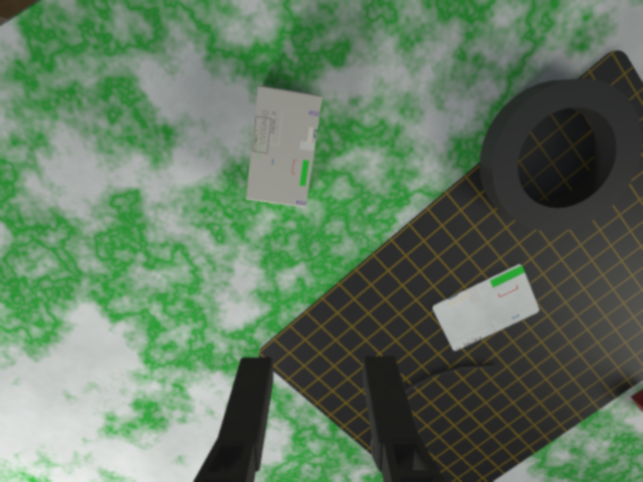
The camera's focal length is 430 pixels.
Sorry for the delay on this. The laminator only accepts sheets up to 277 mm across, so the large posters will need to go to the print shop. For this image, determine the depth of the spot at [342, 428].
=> About 424 mm.
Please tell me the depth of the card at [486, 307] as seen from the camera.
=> About 388 mm.
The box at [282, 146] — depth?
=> About 302 mm.
